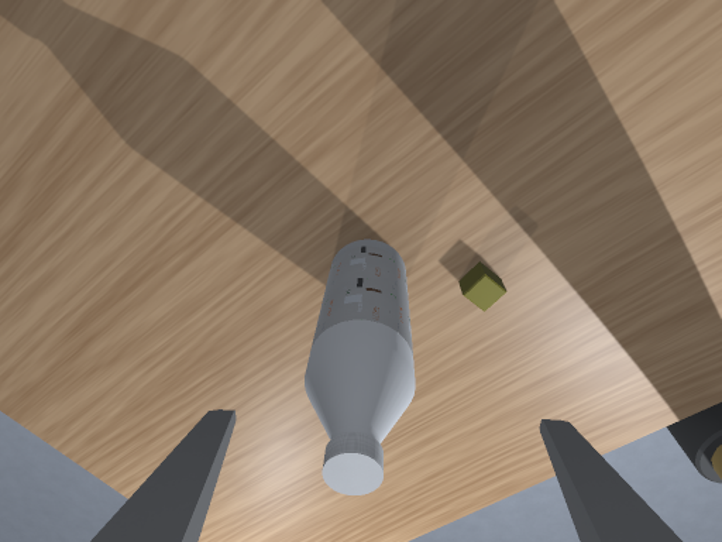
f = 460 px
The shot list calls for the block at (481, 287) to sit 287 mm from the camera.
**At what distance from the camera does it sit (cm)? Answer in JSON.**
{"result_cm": 38.5}

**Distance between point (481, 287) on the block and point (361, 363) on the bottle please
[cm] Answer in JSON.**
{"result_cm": 16.6}

